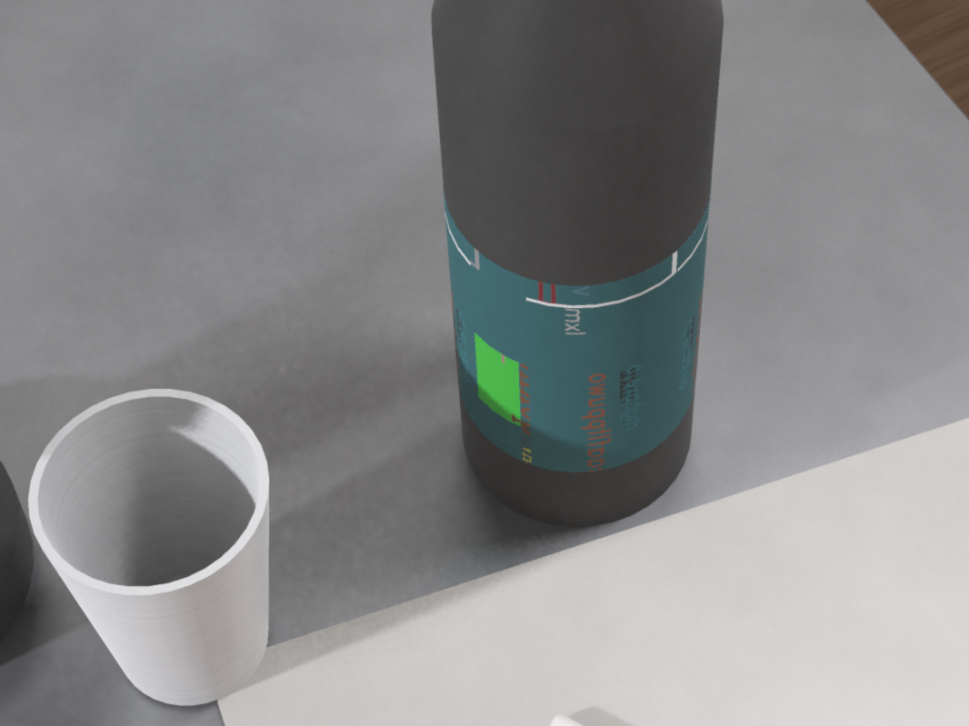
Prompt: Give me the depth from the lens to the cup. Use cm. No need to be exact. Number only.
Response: 83

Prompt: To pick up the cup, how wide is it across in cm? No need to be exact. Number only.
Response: 7

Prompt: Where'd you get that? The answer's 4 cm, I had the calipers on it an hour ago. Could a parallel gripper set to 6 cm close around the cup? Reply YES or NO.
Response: YES.

